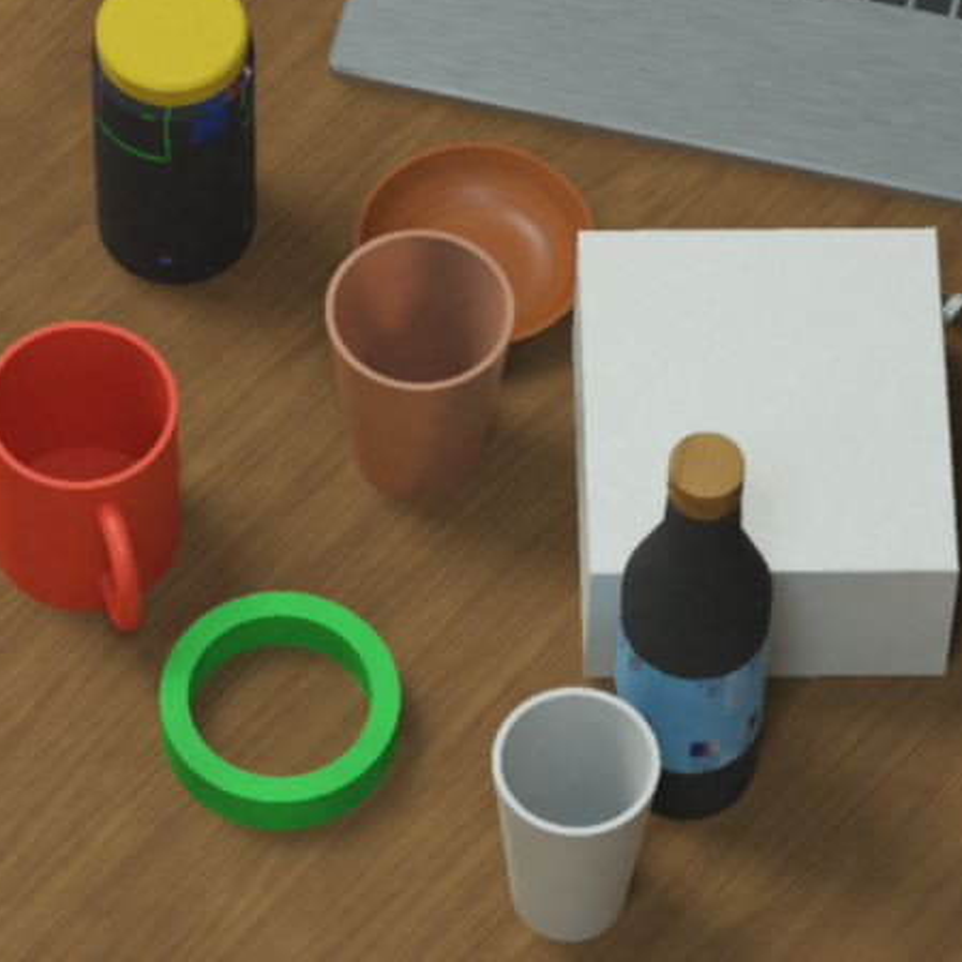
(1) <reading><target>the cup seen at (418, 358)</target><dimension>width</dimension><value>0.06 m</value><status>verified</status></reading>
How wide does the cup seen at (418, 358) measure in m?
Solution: 0.06 m
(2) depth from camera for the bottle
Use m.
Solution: Approx. 2.64 m
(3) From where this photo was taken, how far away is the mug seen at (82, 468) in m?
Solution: Approx. 2.82 m
